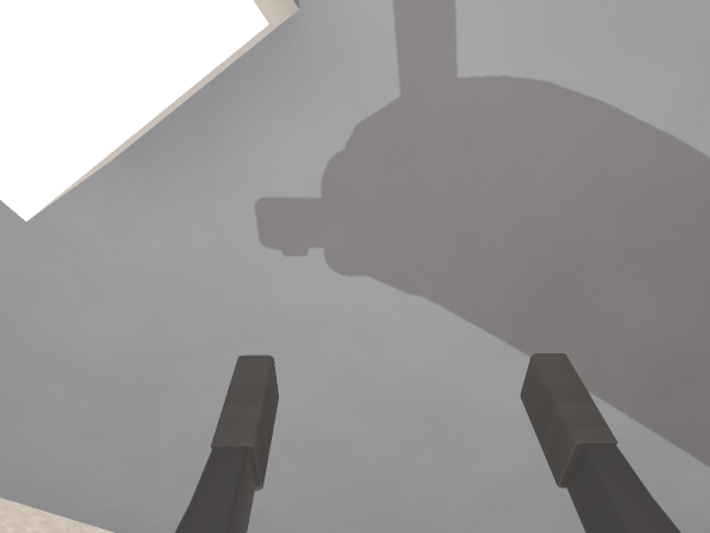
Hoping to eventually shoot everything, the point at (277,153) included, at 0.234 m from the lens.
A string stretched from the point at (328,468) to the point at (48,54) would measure 0.238 m.
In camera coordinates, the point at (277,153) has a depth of 0.158 m.
